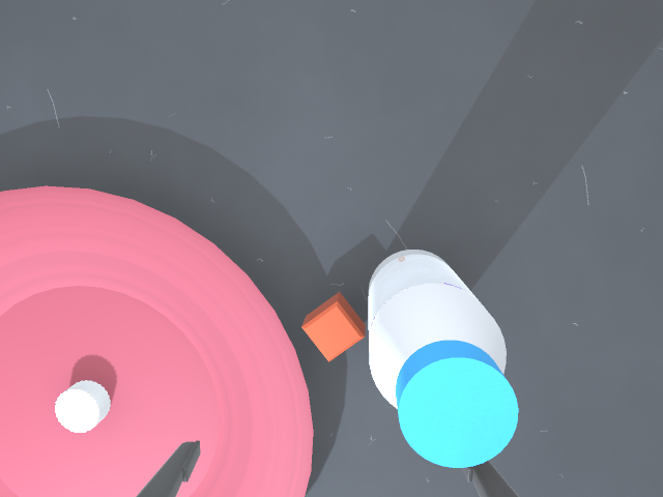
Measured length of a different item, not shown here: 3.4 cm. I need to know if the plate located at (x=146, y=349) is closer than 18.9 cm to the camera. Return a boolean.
false
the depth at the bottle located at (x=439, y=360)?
It's about 12.4 cm away.
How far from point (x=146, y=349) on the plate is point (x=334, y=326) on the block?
Looks like 10.3 cm.
